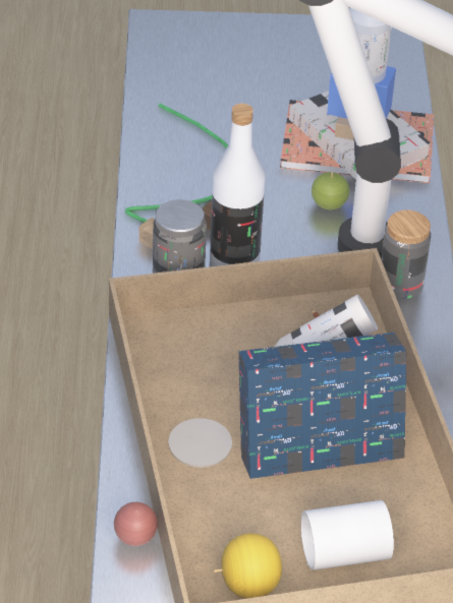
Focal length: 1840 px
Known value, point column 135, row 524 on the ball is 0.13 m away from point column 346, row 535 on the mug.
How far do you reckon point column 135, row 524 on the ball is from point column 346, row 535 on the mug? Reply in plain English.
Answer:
0.13 m
